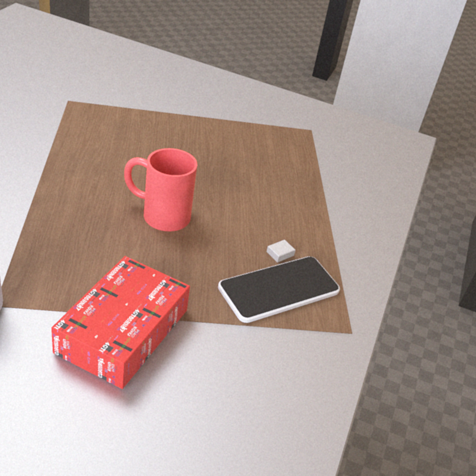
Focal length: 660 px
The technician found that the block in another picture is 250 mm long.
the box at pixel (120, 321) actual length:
145 mm
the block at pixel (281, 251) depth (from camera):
915 mm
